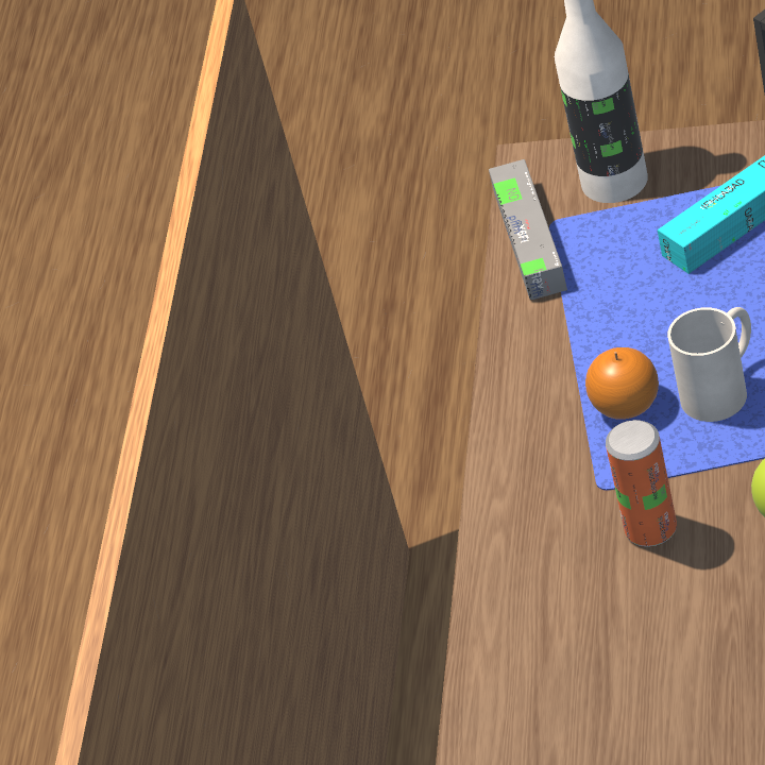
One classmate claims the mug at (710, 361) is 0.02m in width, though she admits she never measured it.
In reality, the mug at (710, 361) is 0.07m wide.
